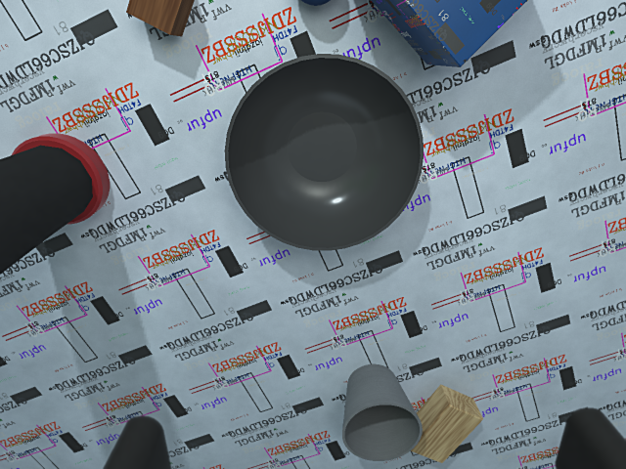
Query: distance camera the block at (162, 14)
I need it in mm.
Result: It's about 338 mm away.
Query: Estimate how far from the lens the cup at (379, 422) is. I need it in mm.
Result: 528 mm from the camera.
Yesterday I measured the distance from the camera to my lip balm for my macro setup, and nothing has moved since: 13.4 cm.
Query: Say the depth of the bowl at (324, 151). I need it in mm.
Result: Somewhere near 419 mm.
